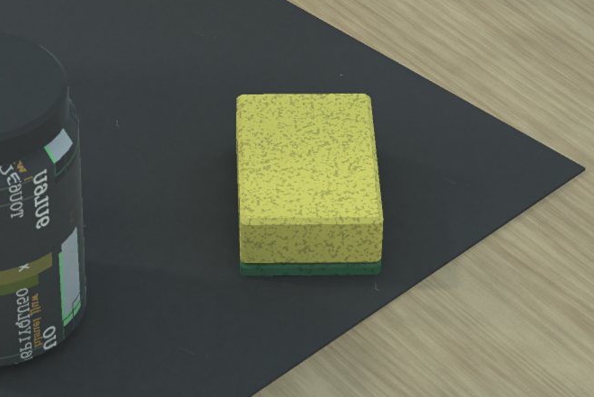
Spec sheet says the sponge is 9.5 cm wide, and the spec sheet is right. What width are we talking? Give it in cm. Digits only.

9.5

